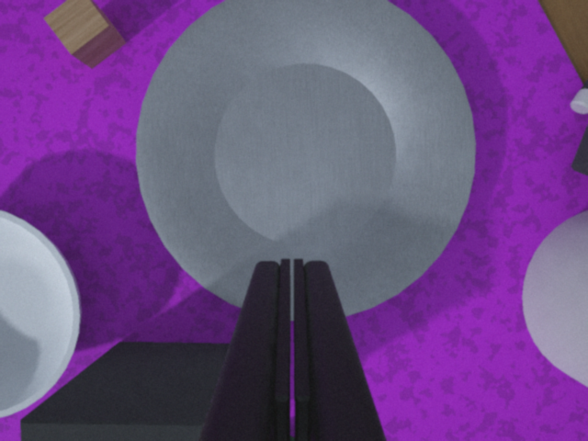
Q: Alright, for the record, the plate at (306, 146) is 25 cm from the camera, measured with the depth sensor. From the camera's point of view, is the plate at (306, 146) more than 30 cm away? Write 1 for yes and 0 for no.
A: 0
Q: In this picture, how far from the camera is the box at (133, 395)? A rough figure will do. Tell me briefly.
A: Depth: 19 cm.
